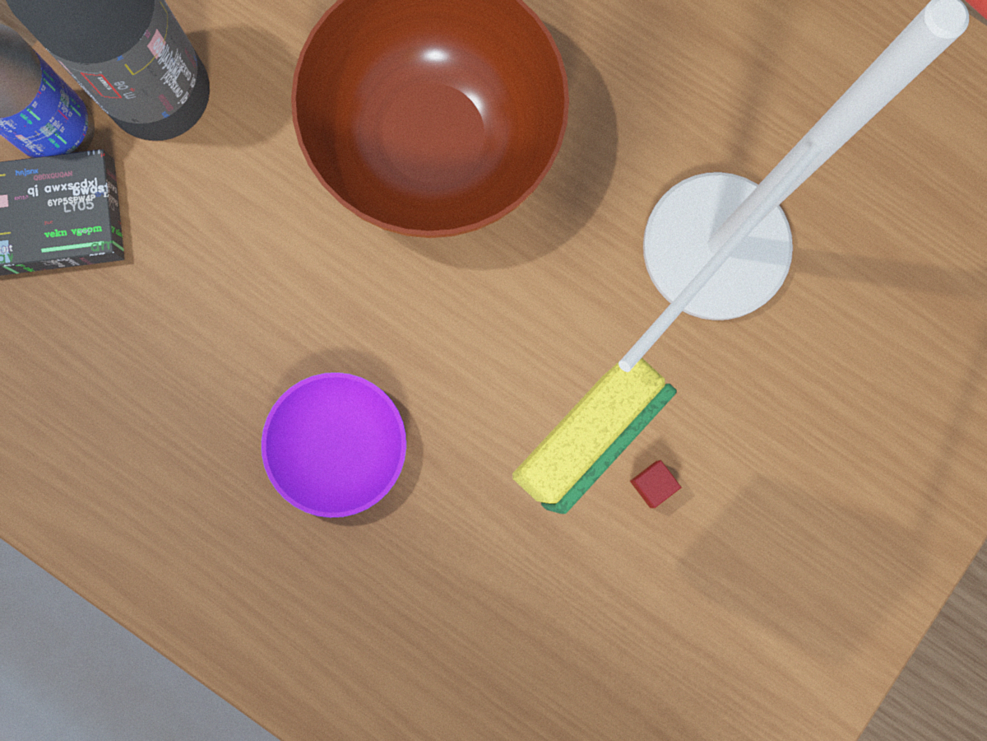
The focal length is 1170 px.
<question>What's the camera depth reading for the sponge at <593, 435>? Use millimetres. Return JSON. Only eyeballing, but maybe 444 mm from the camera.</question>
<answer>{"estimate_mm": 504}</answer>
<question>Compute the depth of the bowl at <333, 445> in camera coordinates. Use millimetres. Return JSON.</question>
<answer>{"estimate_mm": 811}</answer>
